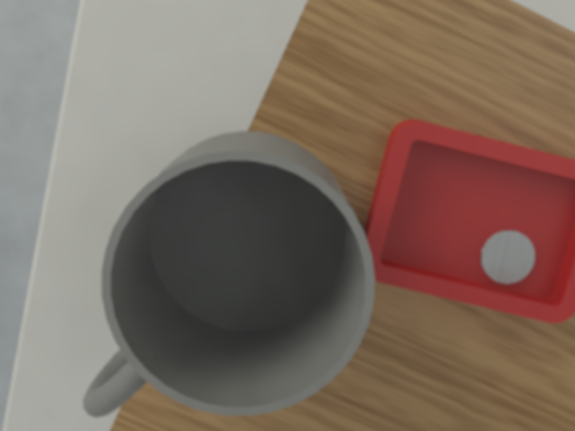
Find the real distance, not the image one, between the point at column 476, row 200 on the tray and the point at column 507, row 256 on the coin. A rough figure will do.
approx. 3 centimeters
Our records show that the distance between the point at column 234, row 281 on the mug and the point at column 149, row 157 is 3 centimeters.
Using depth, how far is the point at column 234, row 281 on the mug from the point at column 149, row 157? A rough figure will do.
3 centimeters
